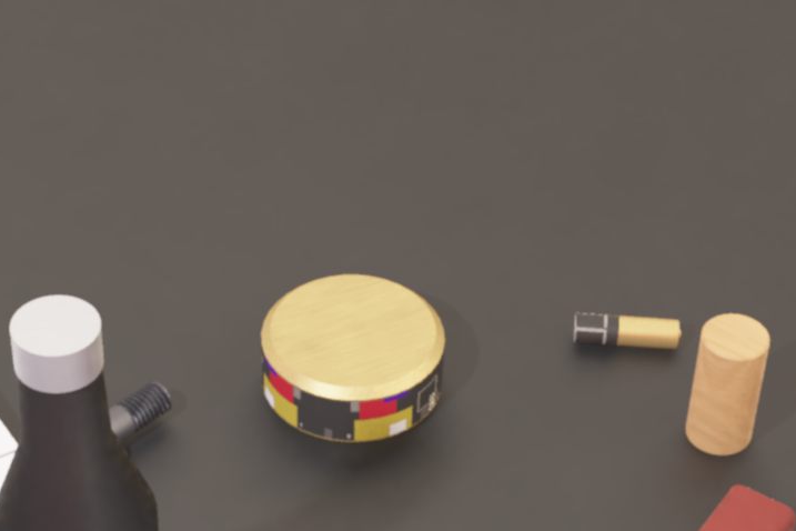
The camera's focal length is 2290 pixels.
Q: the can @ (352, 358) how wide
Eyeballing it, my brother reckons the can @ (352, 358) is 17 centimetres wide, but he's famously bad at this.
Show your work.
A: Distance from the camera ≈ 104.8 cm
Endpoints: (262, 358), (443, 358)
Size in pixels = 443 - 262 = 181 px
Physical size = distance from the camera · size in pixels / focal length = 104.8 · 181 / 2290 = 8.3 cm
